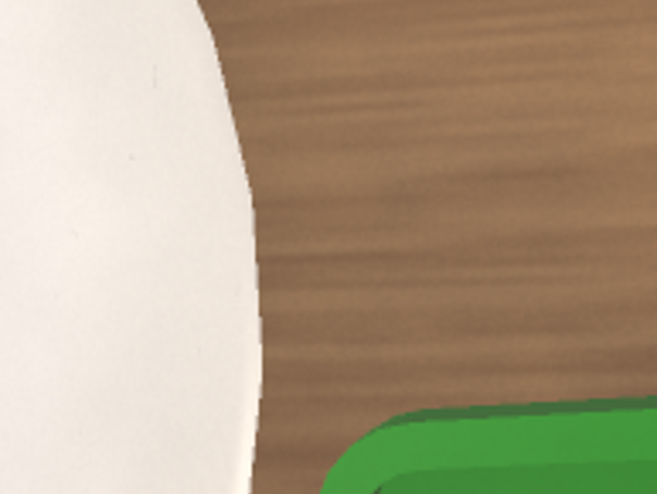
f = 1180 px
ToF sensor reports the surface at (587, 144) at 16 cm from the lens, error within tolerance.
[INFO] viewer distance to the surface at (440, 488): 15.6 cm
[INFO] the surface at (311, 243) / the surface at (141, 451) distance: 3.7 cm
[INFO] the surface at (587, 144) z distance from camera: 16 cm
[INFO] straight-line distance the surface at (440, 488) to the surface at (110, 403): 4.4 cm
